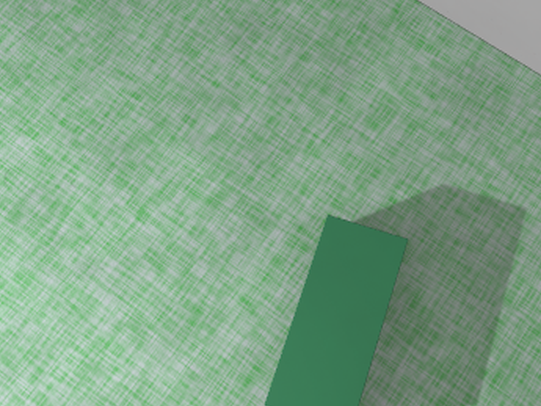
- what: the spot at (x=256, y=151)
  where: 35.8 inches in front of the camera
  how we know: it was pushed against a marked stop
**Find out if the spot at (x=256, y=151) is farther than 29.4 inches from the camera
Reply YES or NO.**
YES

